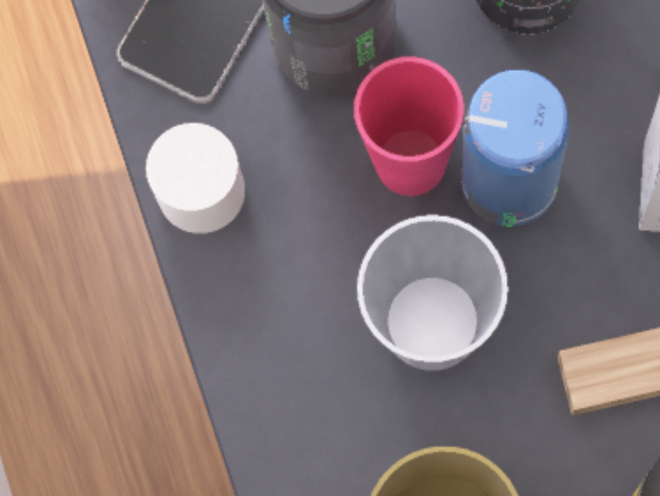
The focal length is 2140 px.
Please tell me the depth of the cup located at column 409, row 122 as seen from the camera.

1.39 m

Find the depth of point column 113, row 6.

1.44 m

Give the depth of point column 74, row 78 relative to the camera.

2.27 m

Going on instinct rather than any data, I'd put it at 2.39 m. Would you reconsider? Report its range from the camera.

2.27 m

